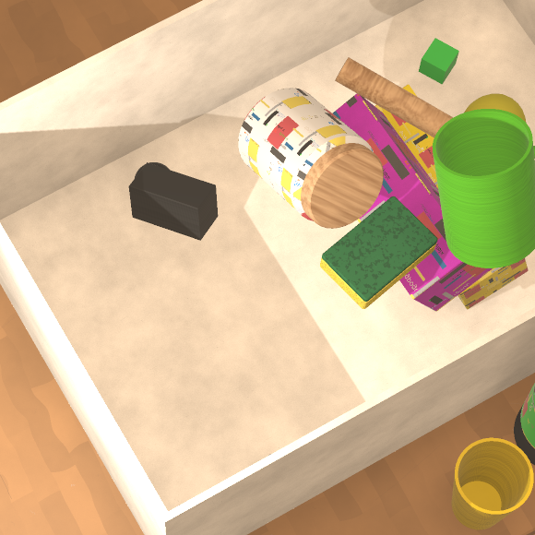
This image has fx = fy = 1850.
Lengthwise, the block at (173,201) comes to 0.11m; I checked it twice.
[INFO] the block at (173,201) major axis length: 0.11m.
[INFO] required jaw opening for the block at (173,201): 0.07m.
